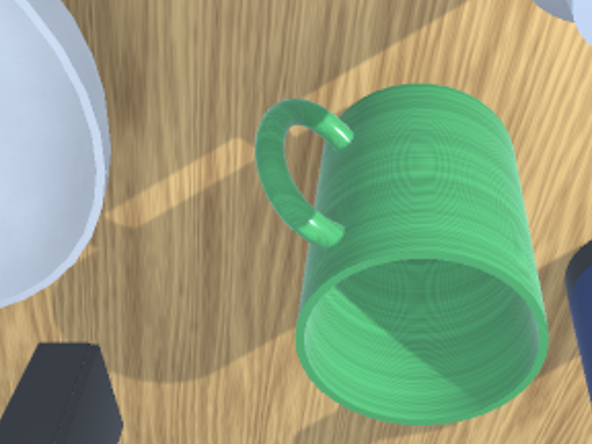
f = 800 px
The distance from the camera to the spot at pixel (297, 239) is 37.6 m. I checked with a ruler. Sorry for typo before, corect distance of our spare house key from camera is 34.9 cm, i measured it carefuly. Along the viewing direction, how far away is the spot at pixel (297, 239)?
It looks closer to 37.6 cm, so I'd double-check that 37.6 m.
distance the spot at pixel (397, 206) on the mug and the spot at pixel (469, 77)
That's roughly 8.4 cm.
